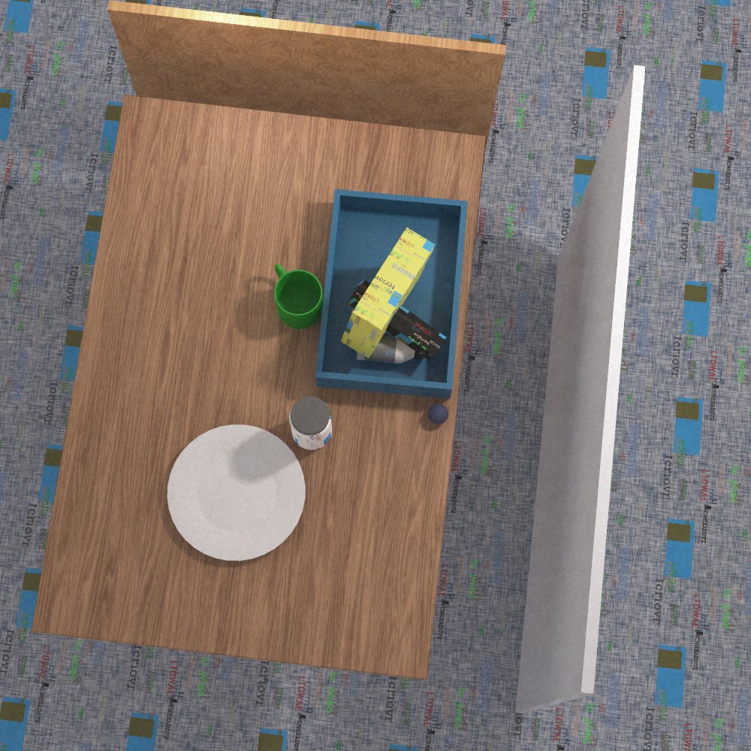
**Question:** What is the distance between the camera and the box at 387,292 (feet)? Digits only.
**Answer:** 9.1

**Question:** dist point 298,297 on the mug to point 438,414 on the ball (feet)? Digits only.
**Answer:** 1.2

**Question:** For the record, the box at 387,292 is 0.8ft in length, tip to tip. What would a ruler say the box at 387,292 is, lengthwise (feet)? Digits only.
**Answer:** 0.8

